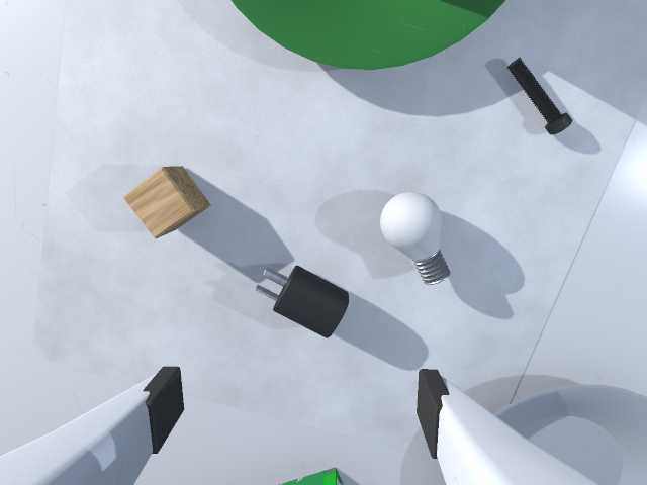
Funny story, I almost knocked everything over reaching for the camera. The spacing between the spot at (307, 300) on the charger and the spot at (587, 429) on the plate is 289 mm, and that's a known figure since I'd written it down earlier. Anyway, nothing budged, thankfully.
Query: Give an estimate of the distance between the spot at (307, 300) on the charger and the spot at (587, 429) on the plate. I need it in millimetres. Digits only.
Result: 289
